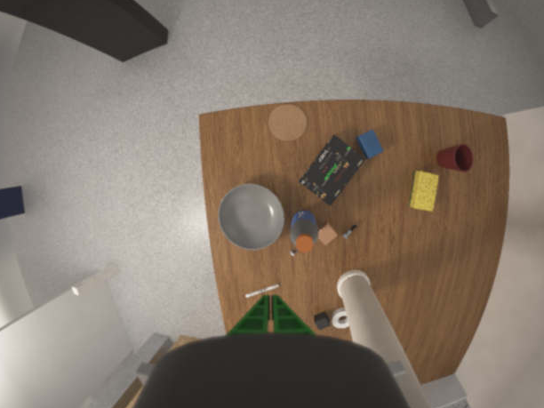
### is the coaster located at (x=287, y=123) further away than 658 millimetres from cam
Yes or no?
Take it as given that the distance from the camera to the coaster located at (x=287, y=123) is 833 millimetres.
Yes

